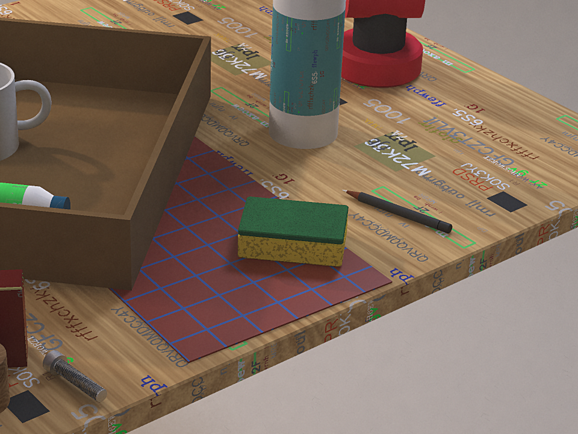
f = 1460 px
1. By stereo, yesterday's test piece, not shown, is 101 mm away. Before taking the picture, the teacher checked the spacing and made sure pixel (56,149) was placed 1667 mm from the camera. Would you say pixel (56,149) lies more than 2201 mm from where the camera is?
Nope.
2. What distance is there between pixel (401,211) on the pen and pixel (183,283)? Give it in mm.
267 mm.
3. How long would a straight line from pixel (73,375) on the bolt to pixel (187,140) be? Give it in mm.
444 mm.
